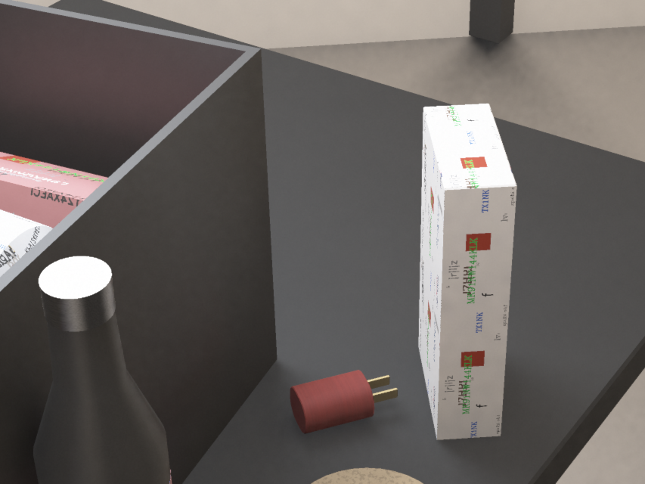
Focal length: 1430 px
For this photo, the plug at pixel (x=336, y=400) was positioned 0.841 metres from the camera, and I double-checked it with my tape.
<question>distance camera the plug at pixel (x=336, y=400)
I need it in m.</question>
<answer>0.841 metres</answer>
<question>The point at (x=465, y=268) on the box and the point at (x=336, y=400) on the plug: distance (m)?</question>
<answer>0.125 metres</answer>
